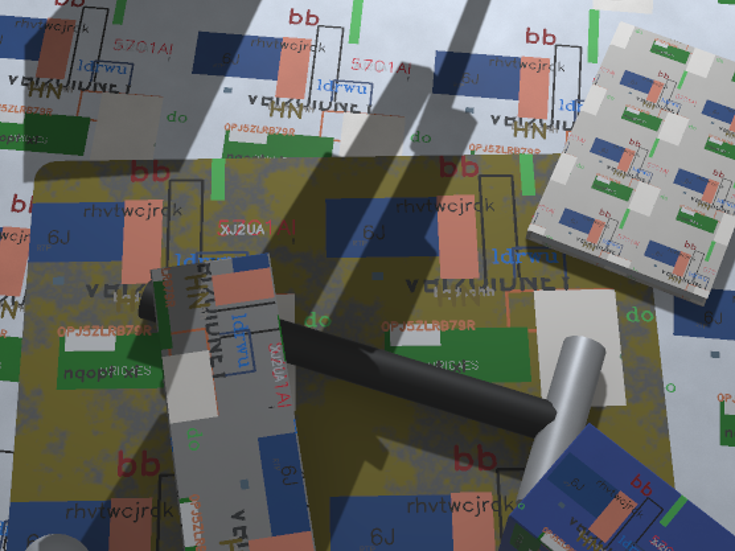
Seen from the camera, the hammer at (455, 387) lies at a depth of 987 mm.
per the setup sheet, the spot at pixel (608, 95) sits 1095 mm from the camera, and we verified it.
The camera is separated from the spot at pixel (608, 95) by 1095 mm.
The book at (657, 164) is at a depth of 1072 mm.
